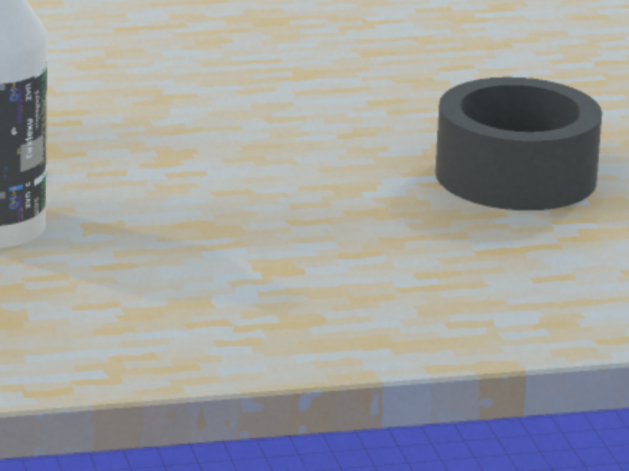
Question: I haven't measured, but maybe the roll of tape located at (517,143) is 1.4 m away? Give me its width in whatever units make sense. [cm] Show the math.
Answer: Depth: about 207.2 cm
Edges: (438, 139), (599, 148)
Span in pixels = sqrt((599 - 438)^2 + (148 - 139)^2) = 161 px
Focal length: about 3280 px
Real span = depth * span in pixels / focal length = 207.2 * 161 / 3280 = 10.2 cm
